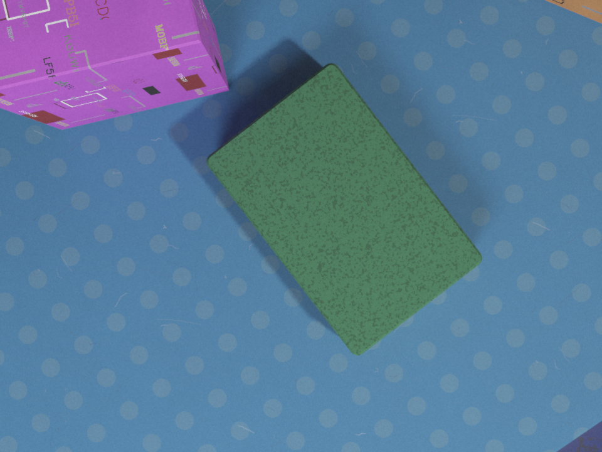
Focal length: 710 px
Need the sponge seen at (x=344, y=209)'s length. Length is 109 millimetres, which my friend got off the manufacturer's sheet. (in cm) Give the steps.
True size ≈ 10.9 cm, as given
There's nothing to calculate: the length is 10.9 cm.
